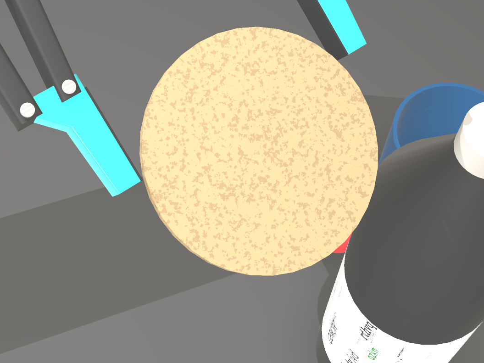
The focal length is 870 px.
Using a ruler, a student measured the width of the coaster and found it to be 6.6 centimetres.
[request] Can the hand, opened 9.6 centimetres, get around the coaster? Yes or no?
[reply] yes
